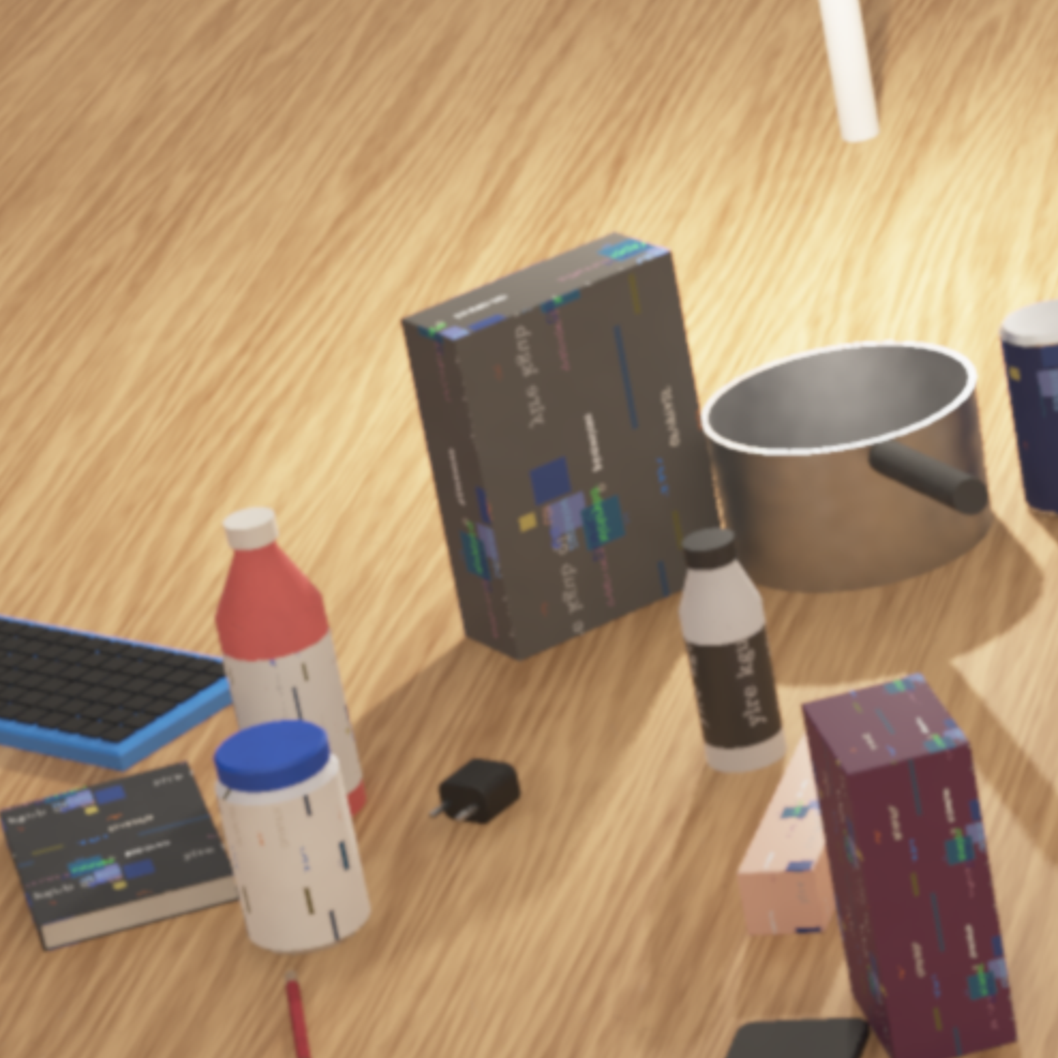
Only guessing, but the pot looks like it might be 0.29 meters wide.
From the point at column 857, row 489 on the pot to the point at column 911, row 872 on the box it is 0.61 meters.
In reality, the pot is 0.16 meters wide.
